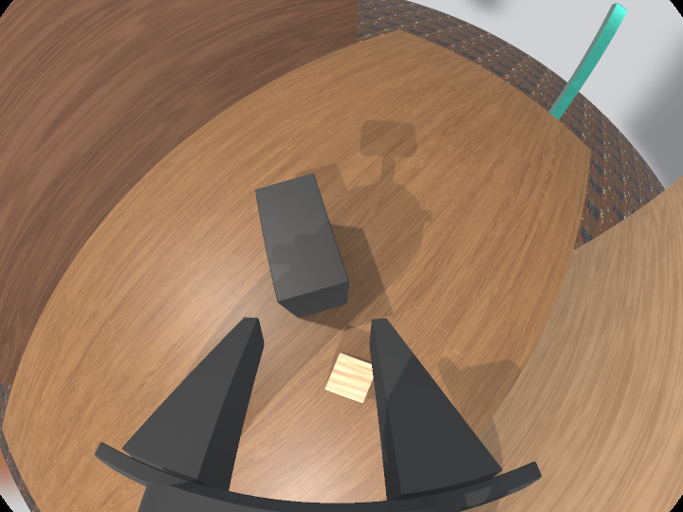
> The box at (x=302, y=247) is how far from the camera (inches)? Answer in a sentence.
The camera is 8 inches from the box at (x=302, y=247).
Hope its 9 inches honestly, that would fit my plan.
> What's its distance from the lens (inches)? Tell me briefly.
Approximately 8 inches.
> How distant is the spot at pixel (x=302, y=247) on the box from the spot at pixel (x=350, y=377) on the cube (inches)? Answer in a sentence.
It's about 5 inches.
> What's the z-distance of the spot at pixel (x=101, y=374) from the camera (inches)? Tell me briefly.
Roughly 9 inches from the viewpoint.
